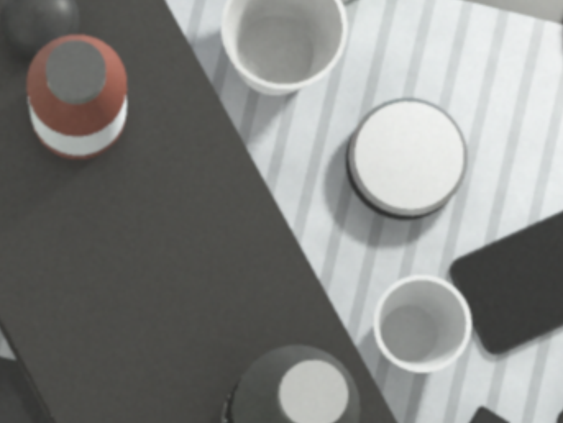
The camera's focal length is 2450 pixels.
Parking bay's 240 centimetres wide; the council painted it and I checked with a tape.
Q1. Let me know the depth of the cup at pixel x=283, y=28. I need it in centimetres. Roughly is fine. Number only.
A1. 178

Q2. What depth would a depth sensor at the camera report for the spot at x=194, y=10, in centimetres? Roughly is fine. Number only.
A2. 178

